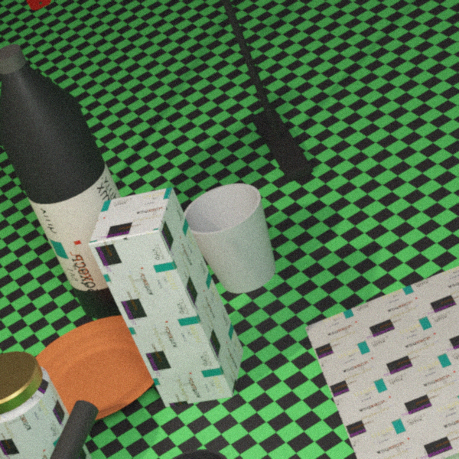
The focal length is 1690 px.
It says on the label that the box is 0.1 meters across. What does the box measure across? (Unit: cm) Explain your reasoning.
Real size = 10.0 cm, as given
No estimate is needed, so the answer is 10.0 cm.
